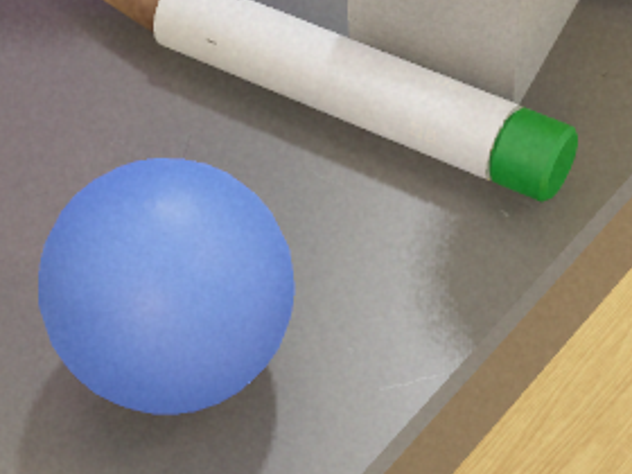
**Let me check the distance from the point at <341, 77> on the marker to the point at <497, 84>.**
About 2.8 cm apart.

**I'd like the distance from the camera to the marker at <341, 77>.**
About 28.9 cm.

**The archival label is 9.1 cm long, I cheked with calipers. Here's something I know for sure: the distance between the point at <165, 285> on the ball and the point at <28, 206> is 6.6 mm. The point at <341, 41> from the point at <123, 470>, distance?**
About 8.8 cm apart.

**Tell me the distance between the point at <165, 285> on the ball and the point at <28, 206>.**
Roughly 6.6 cm. The 6.6 mm figure must have the wrong number or unit.

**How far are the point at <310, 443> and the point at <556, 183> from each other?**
Close to 6.4 cm.

